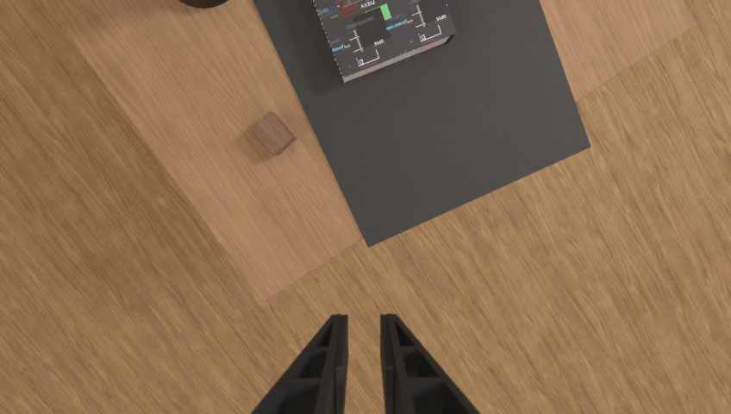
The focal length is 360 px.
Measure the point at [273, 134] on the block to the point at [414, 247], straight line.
92.1 centimeters.
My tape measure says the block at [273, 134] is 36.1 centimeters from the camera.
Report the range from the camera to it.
36.1 centimeters.
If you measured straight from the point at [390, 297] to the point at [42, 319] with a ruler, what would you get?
116.6 centimeters.
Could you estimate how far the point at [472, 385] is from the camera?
129.6 centimeters.
